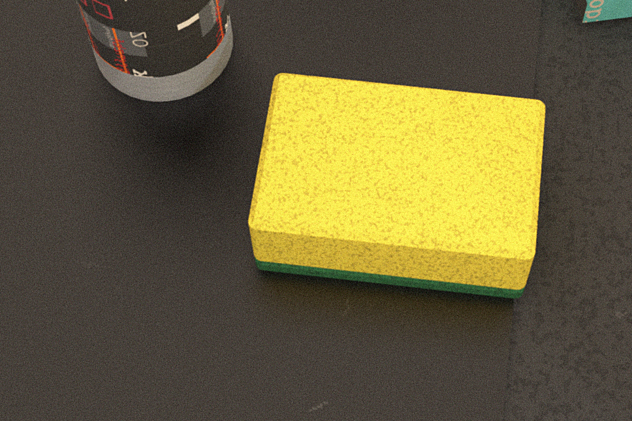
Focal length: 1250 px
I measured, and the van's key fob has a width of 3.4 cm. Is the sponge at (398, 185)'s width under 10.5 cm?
yes
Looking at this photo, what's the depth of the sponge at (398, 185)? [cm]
38 cm
